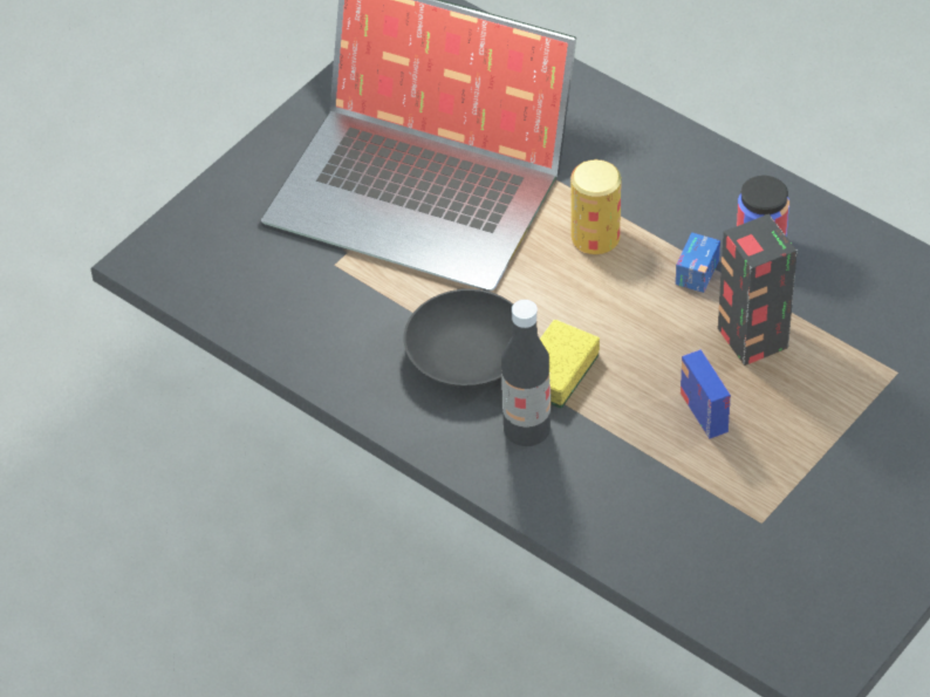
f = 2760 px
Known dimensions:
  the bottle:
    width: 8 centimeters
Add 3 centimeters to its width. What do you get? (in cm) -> 11 centimeters.
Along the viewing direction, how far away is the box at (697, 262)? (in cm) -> Approx. 492 centimeters.
